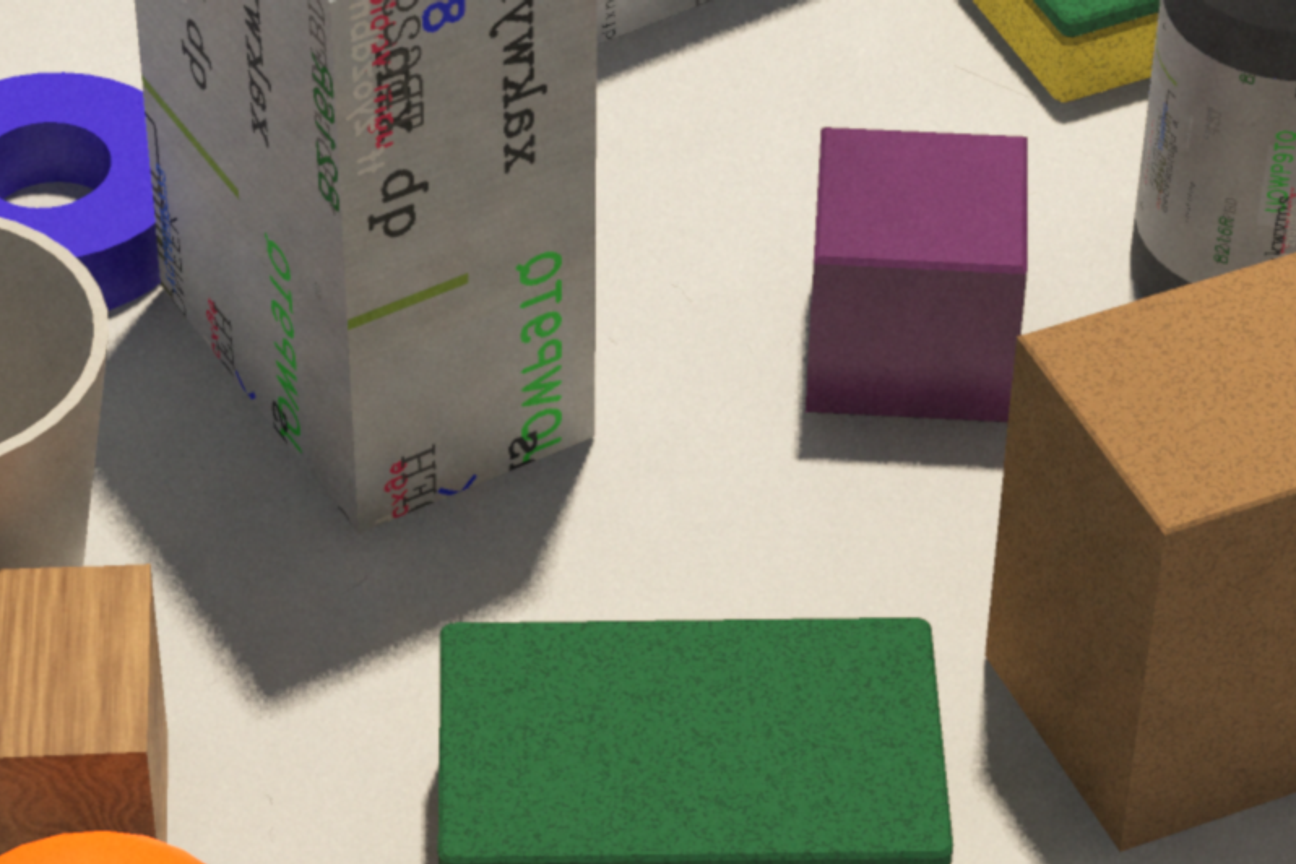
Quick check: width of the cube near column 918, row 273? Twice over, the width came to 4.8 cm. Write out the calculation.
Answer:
Real size = 4.8 cm (as stated)
There's nothing to calculate: the width is 4.8 cm.
